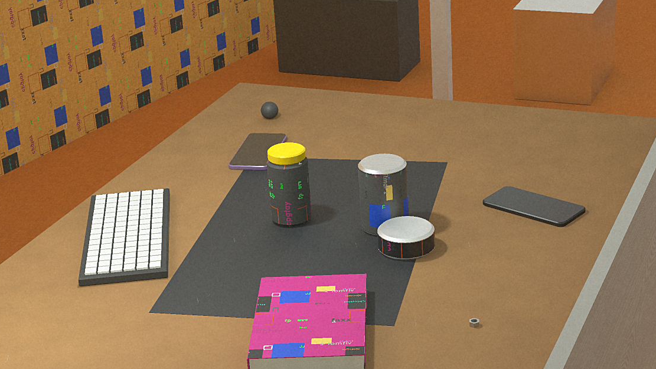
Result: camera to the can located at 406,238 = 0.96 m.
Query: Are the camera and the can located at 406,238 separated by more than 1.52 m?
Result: no
